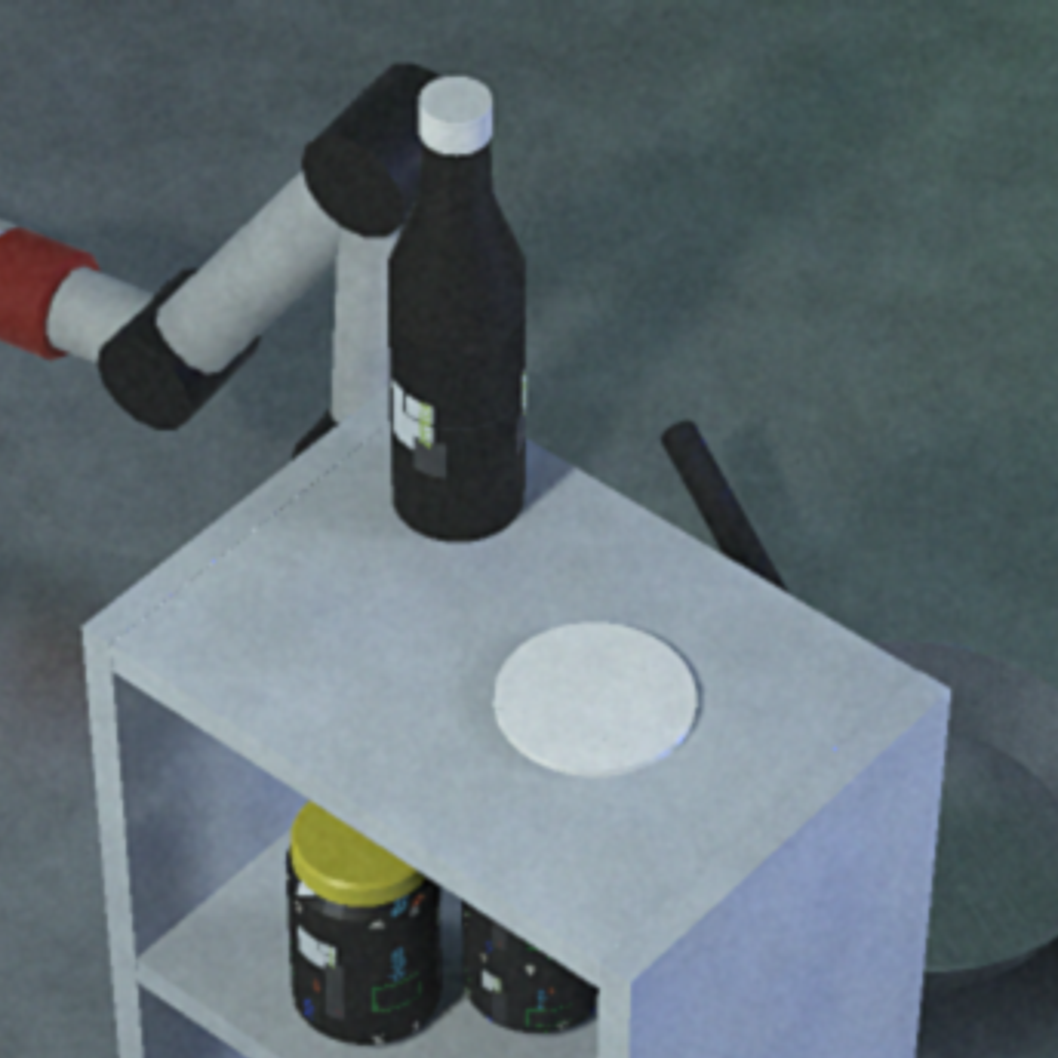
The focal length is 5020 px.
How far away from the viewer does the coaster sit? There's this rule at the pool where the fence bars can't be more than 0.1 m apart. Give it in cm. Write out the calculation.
Physical size ≈ 8.5 cm
Edge pixels: (496, 699), (693, 699)
Apparent size = 693 − 496 = 197 px
Depth = focal length × physical size / apparent size = 5020 × 8.5 / 197 = 216.6 cm
